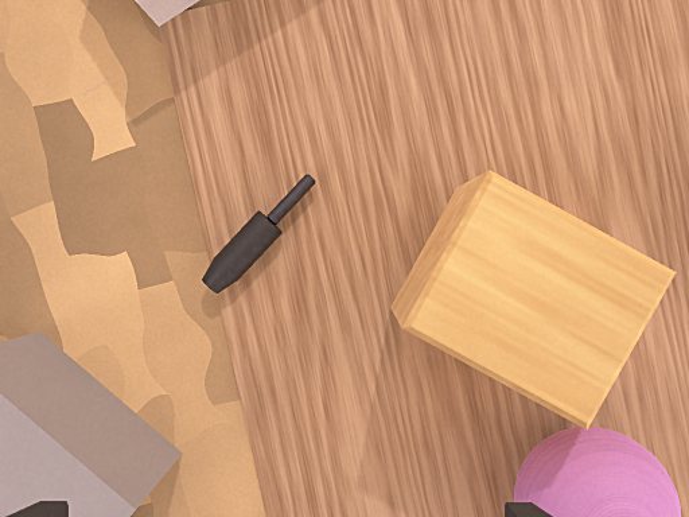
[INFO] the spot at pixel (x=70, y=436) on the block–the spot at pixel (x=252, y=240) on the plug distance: 7.1 cm.
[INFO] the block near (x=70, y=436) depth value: 17.1 cm.
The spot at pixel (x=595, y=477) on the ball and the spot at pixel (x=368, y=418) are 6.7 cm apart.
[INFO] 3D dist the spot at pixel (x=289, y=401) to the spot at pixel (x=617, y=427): 9.9 cm.
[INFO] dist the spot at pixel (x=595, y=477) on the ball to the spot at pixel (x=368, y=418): 6.7 cm.
